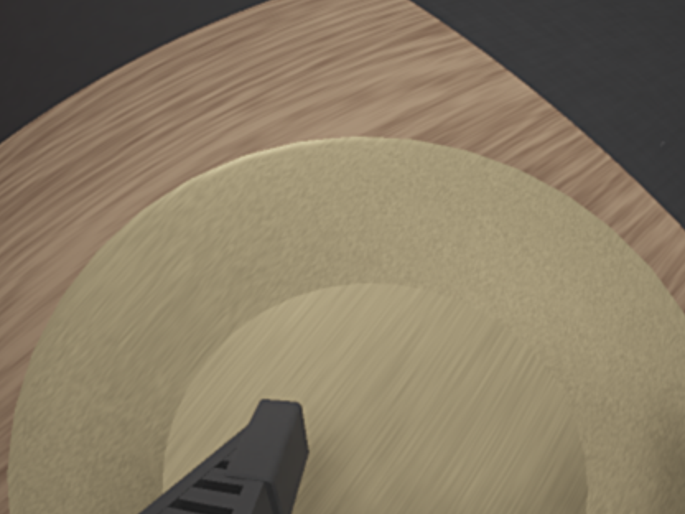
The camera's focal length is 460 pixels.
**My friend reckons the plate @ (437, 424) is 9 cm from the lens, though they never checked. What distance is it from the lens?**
Around 11.8 cm.

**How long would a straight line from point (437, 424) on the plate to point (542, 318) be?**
Around 4.6 cm.

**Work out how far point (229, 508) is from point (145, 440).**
Around 6.2 cm.

